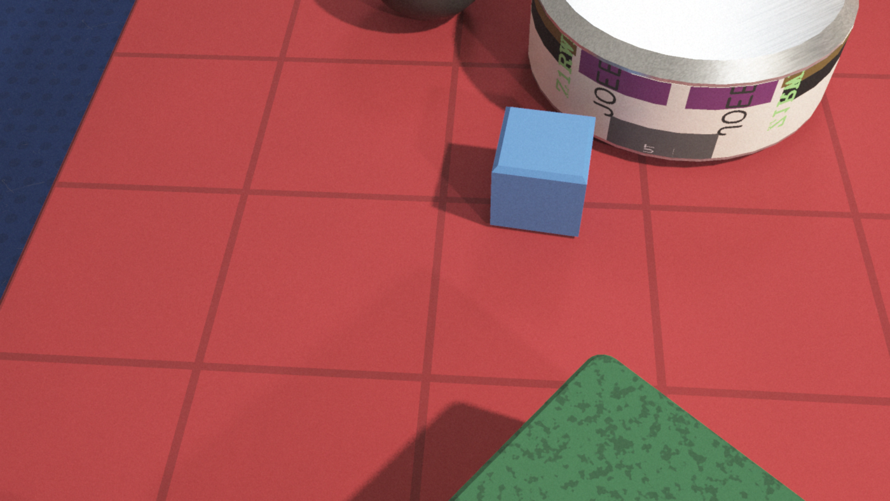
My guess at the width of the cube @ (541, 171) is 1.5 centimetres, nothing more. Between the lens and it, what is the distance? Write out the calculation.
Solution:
Actual size ≈ 2.2 cm
Edges: (493, 164), (587, 177)
Size in the image = √((587 - 493)² + (177 - 164)²) = 95 px
Focal length ≈ 870 px
Distance from the camera = focal length × actual size / size in the image = 870 × 2.2 / 95 = 20.1 cm
